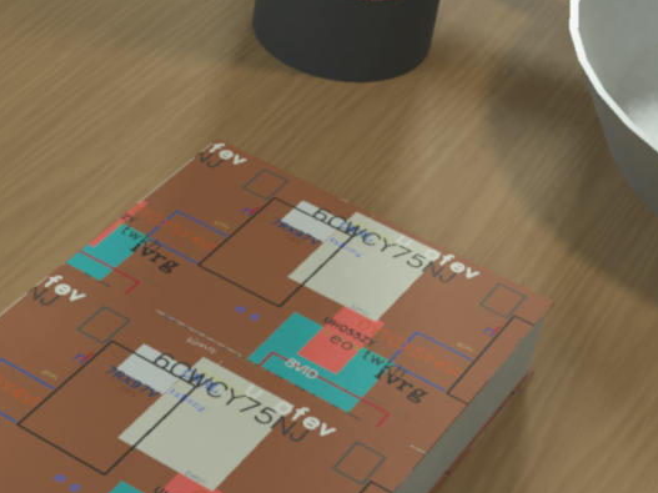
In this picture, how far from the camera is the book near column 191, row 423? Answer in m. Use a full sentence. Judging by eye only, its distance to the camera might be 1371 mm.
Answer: The depth of the book near column 191, row 423 is 0.544m.
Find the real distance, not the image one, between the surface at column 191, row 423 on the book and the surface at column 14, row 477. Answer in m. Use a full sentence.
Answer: Taking depth into account, the surface at column 191, row 423 on the book and the surface at column 14, row 477 are 0.056m apart.
